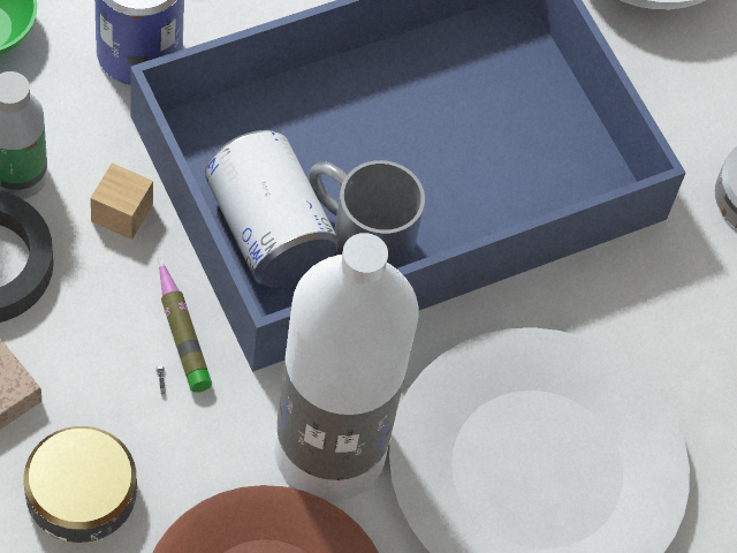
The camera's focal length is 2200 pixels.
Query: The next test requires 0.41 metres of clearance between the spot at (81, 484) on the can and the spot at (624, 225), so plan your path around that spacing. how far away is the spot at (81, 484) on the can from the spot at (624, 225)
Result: 0.5 metres
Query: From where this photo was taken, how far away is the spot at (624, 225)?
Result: 1.83 metres
